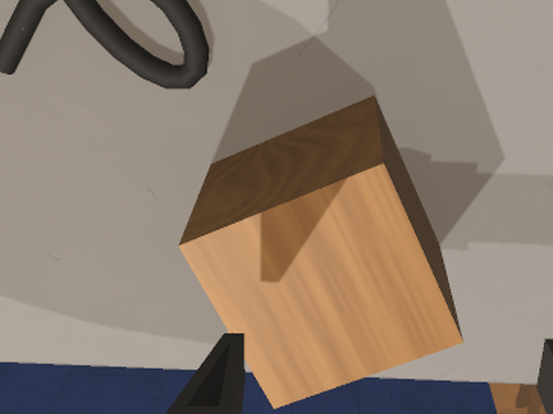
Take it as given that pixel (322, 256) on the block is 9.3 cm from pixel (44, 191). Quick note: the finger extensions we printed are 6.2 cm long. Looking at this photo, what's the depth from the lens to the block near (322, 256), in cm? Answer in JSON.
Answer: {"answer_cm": 17.6}
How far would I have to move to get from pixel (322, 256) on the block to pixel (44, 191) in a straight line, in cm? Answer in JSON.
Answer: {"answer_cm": 9.3}
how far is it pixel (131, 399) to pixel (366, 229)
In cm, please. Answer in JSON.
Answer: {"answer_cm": 68.4}
